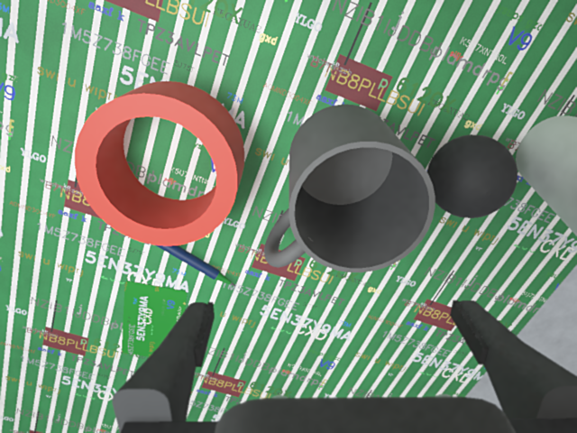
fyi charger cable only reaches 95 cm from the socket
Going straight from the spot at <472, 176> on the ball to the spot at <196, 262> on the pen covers 21.7 cm.
